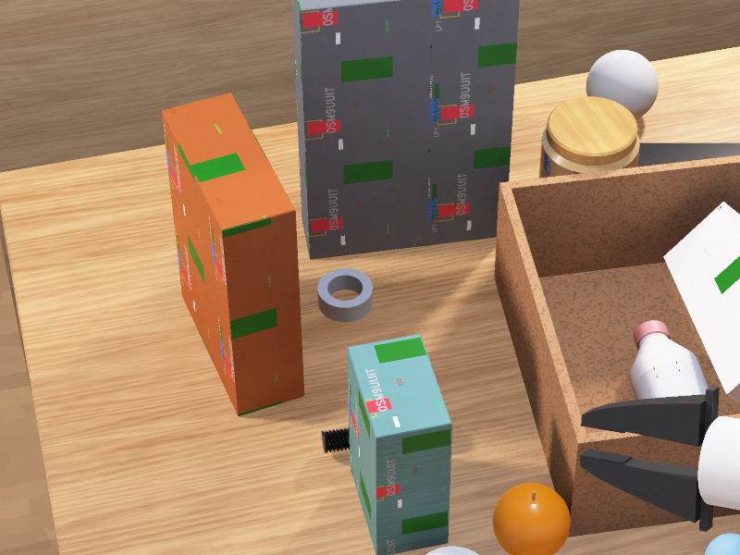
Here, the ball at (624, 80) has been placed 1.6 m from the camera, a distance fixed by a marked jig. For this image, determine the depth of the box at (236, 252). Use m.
The camera is 1.3 m from the box at (236, 252).
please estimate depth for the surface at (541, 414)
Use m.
It's 1.39 m away.
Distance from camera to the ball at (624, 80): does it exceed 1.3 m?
Yes.
